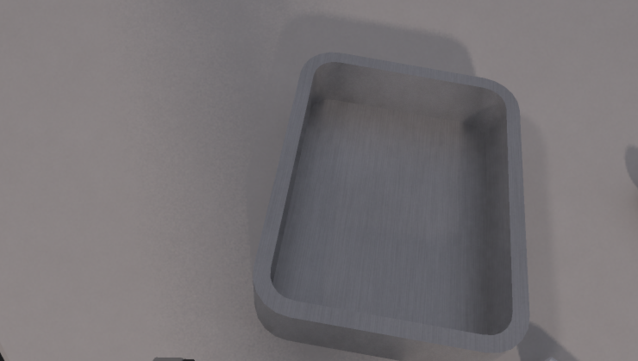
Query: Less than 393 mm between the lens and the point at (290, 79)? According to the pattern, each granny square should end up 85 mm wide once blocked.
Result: Yes
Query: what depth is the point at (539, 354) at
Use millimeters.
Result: 234
